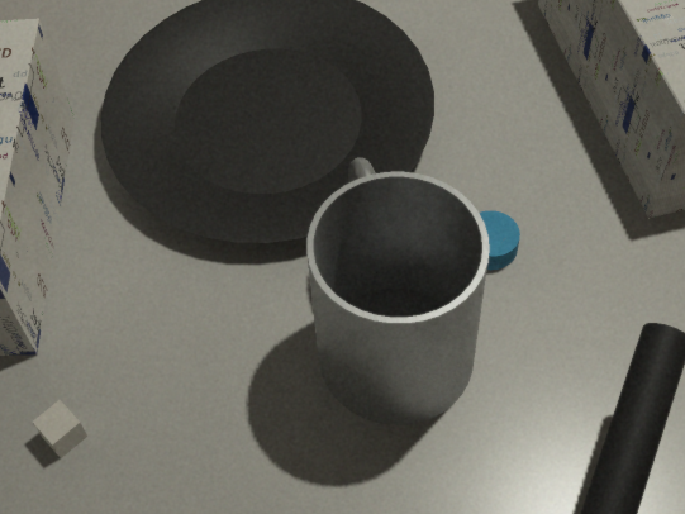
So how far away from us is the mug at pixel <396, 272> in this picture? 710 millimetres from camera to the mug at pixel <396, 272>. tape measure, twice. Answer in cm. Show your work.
Depth ≈ 71.0 cm (given)
So the depth is 71.0 cm.
